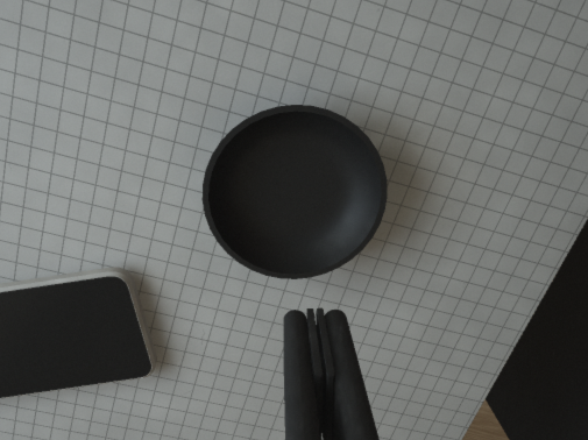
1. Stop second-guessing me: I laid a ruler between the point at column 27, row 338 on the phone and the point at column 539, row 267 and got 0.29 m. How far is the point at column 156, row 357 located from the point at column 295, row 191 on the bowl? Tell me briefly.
Straight line: 0.13 m.
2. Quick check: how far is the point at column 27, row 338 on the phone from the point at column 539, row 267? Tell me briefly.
I get 0.29 m.
